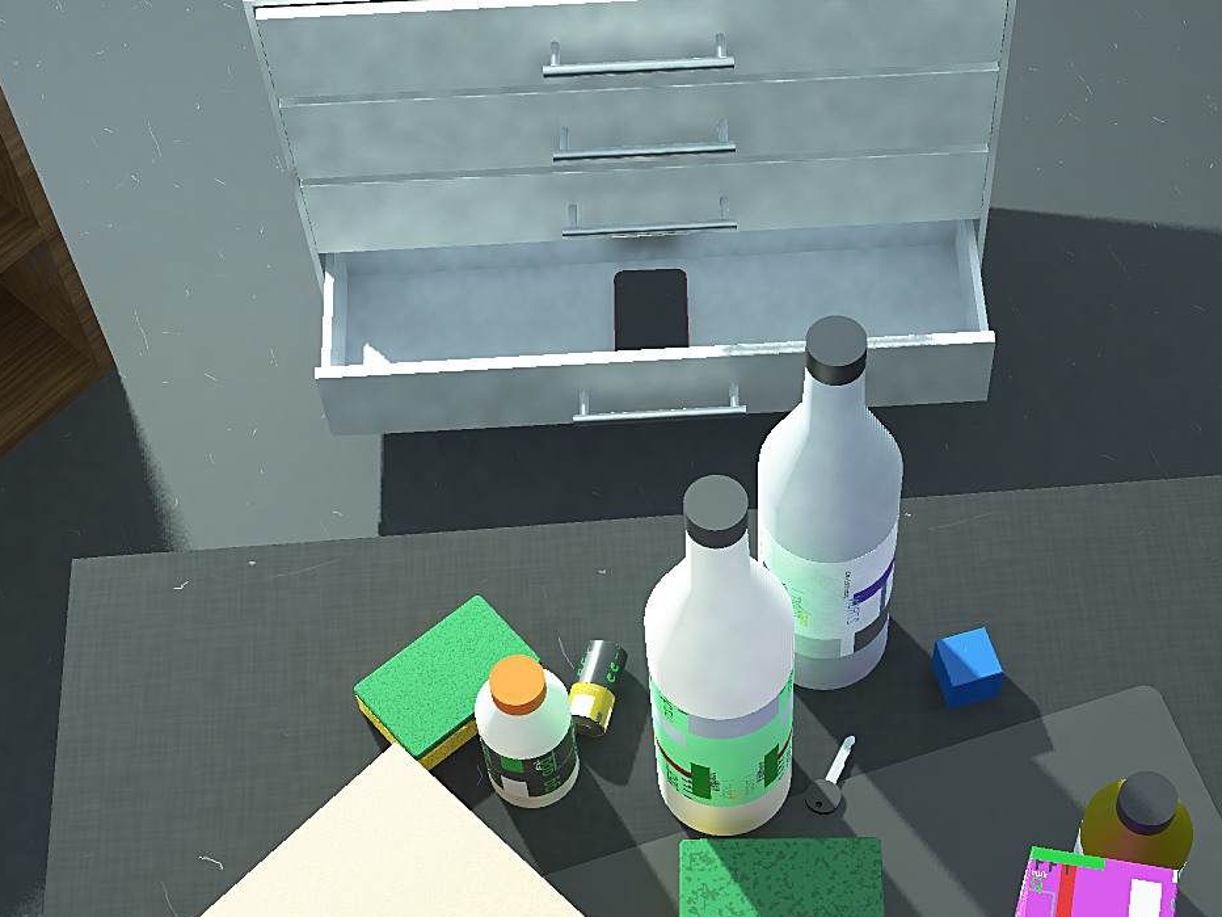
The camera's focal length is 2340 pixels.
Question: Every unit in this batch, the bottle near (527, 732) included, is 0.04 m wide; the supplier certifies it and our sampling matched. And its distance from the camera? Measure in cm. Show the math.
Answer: Physical size ~ 4.0 cm (given)
Endpoints: (481, 740), (571, 722)
Apparent size = sqrt((571 - 481)**2 + (740 - 722)**2) = 92 px
Depth = focal length * physical size / apparent size = 2340 * 4.0 / 92 = 101.7 cm
